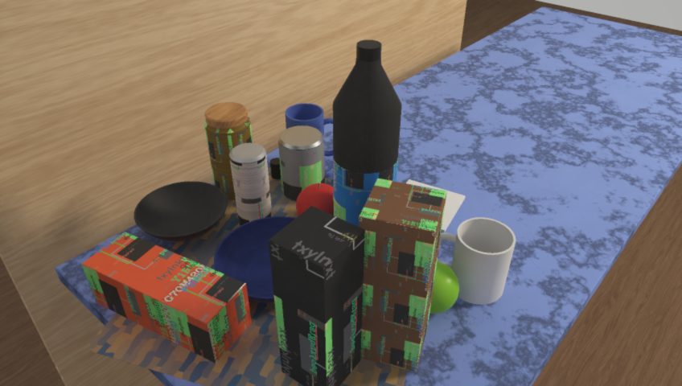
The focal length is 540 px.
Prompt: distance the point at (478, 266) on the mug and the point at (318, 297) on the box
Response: approximately 26.2 cm

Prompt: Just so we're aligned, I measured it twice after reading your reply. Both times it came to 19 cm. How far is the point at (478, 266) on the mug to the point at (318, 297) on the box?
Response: 19 cm

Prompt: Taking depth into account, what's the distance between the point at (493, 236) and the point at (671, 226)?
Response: approximately 143.8 cm

